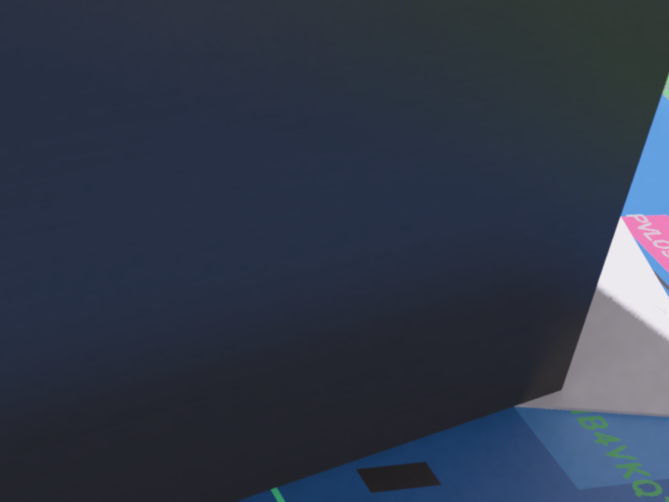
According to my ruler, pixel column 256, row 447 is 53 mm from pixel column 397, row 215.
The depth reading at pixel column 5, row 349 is 302 mm.
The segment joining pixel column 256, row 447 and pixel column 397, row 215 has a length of 53 mm.
